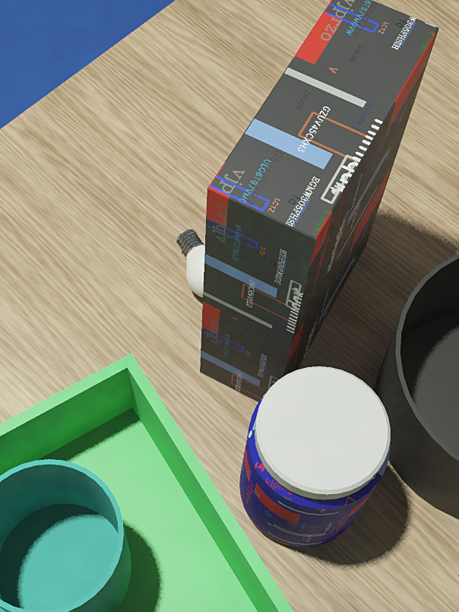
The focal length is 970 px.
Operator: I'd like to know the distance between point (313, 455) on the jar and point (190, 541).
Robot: about 141 millimetres
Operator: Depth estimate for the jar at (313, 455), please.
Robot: about 546 millimetres
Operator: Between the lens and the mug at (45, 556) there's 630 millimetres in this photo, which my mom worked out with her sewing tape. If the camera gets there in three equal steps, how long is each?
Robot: 210 millimetres
